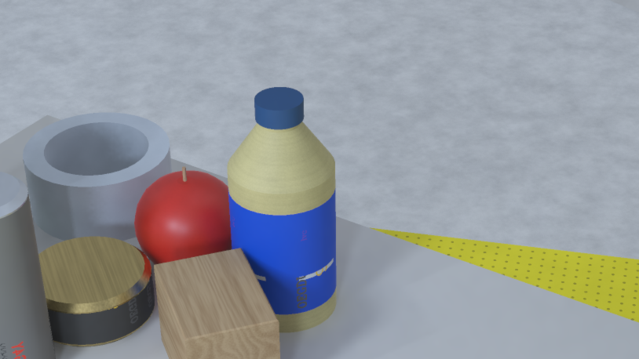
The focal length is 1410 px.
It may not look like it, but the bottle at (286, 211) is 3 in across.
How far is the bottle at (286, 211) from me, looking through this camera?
39.4 in from the camera.
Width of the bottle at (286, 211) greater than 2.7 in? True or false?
True.
